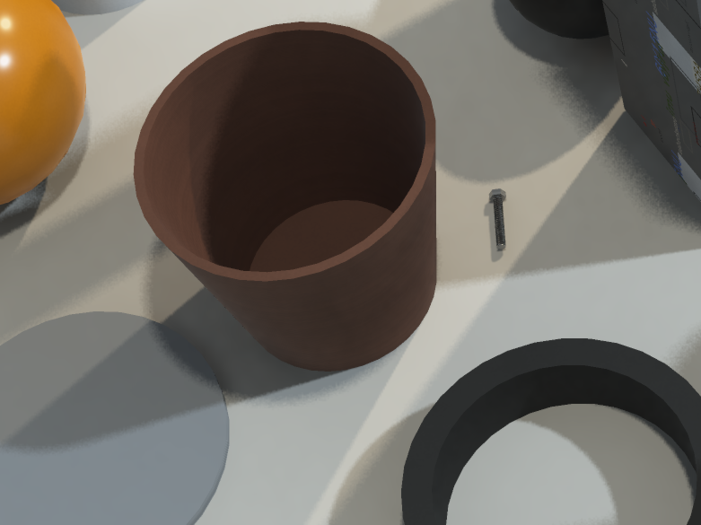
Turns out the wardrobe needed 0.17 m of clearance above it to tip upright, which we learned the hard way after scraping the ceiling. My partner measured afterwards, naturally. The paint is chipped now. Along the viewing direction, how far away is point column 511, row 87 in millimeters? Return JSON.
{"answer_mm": 857}
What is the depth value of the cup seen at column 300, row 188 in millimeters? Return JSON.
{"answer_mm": 837}
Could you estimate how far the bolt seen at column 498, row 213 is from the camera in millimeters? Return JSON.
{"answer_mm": 828}
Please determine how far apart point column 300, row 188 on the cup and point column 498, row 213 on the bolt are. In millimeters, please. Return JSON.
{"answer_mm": 63}
